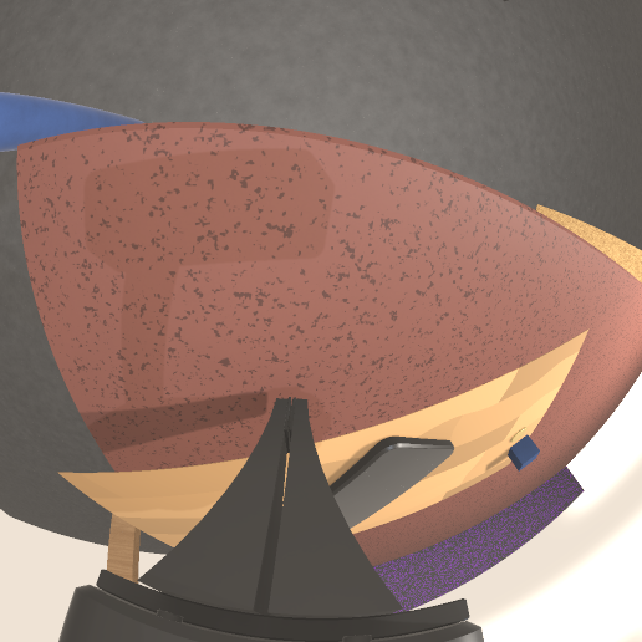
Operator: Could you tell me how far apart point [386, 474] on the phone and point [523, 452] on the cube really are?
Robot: ~0.197 metres
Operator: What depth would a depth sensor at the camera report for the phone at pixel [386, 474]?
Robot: ~0.161 metres
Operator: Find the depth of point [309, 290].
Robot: ~0.089 metres
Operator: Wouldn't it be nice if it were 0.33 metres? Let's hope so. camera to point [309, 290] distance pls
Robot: ~0.089 metres
